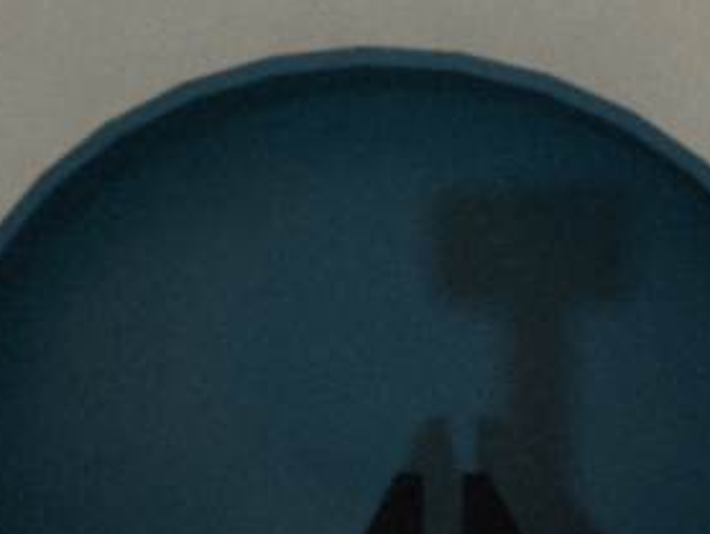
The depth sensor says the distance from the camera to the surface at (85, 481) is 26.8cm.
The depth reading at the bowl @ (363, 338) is 26.9cm.
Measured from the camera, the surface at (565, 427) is 27.3cm away.
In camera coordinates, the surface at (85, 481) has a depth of 26.8cm.
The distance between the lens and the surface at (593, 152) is 20.9cm.
